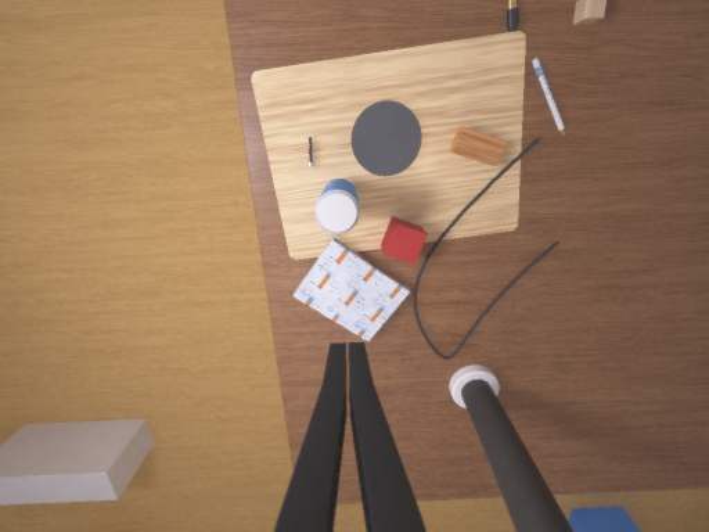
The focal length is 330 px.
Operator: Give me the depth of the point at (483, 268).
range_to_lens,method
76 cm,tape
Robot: 76 cm
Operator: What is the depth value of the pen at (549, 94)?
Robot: 62.6 cm
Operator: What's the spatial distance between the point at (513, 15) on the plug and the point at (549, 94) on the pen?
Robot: 15.5 cm
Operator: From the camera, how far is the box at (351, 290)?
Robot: 74.1 cm
